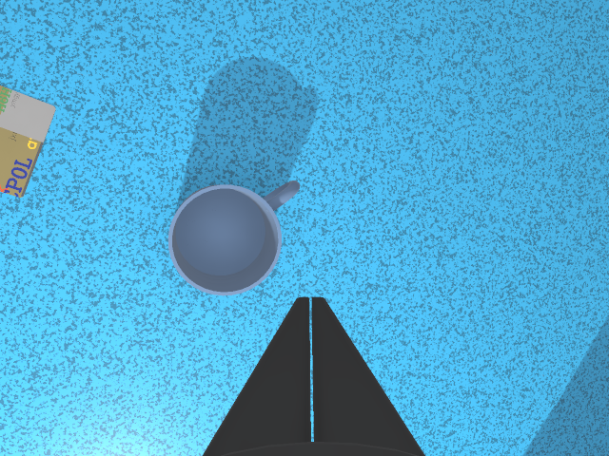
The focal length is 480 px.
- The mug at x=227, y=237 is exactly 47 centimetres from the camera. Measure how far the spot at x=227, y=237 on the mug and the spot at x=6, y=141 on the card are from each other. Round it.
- 21 centimetres
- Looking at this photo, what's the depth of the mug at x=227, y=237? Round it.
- The depth is 47 centimetres.
